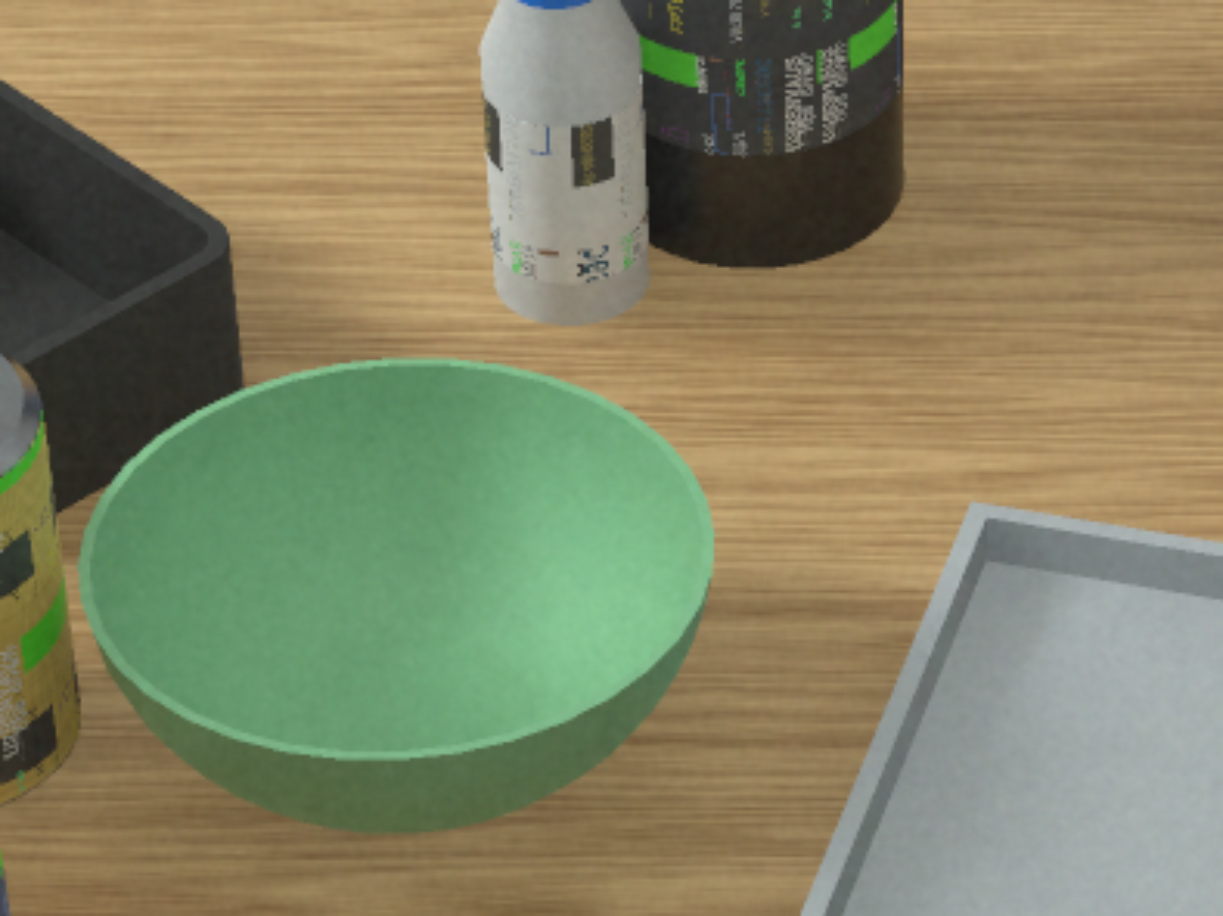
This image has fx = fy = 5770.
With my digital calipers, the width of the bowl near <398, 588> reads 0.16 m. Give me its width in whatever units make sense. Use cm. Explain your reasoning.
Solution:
Real size = 16.0 cm, as given
No estimate is needed, so the answer is 16.0 cm.
